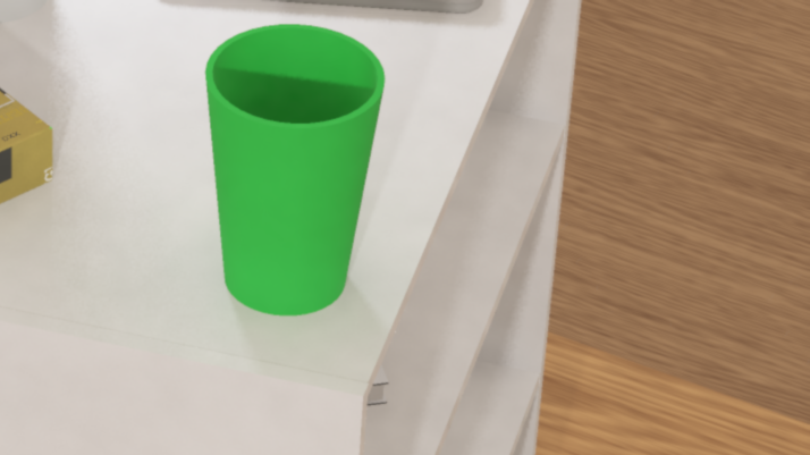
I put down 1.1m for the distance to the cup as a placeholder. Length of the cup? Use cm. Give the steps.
Depth ≈ 170.9 cm
Edges: (250, 308), (304, 25)
Apparent size = √((304 - 250)² + (308 - 25)²) = 288 px
Focal length ≈ 4220 px
Real size = depth · apparent size / focal length = 170.9 · 288 / 4220 = 11.7 cm
